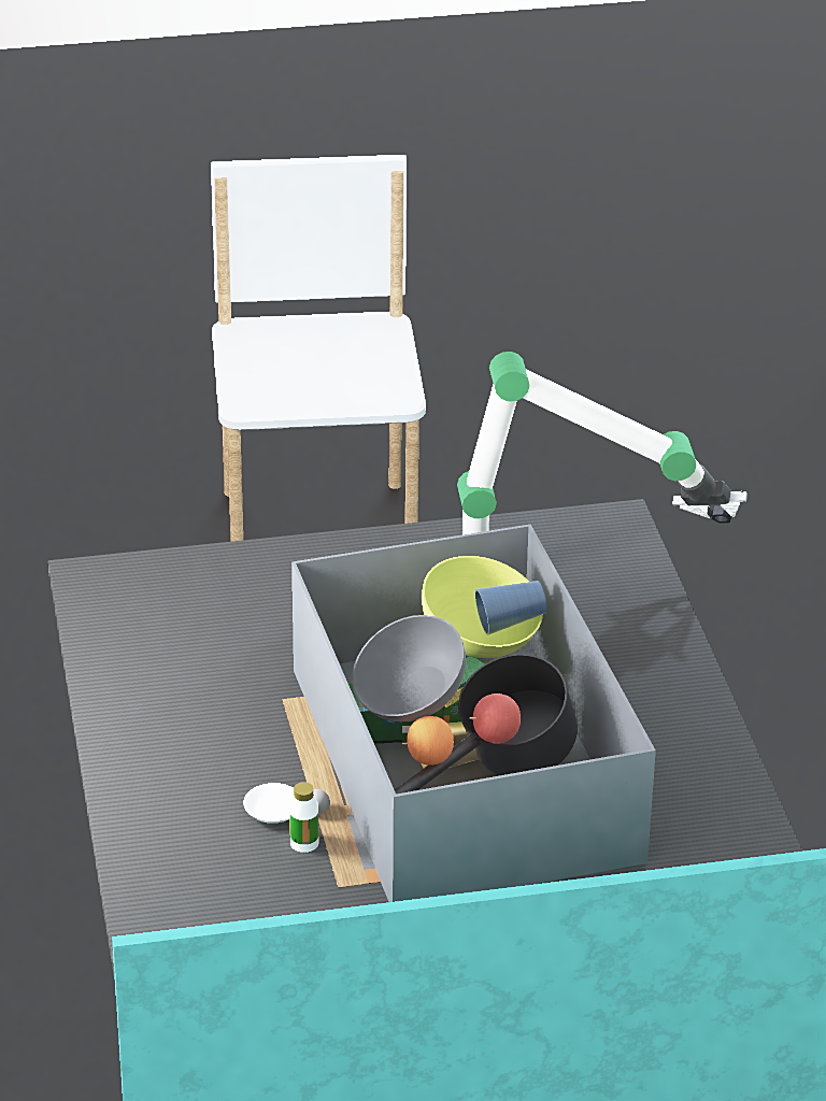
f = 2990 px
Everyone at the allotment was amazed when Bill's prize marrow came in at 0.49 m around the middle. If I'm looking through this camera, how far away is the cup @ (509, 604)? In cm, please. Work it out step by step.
Real size: about 6.3 cm
Opposite edges: (506, 585), (516, 624)
Size in the image = sqrt((516 - 506)^2 + (624 - 585)^2) = 40 px
Distance = focal length * real size / size in the image = 2990 * 6.3 / 40 = 470.9 cm
